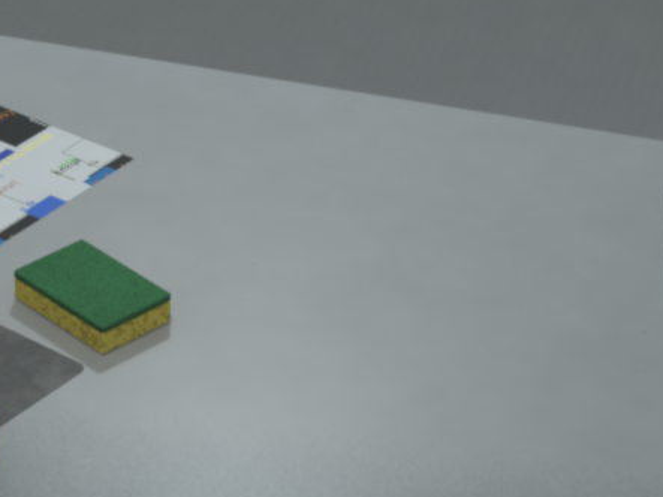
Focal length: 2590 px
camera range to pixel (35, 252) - 195 centimetres
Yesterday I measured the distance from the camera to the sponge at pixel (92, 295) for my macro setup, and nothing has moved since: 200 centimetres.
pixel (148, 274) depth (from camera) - 207 centimetres
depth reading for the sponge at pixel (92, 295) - 200 centimetres
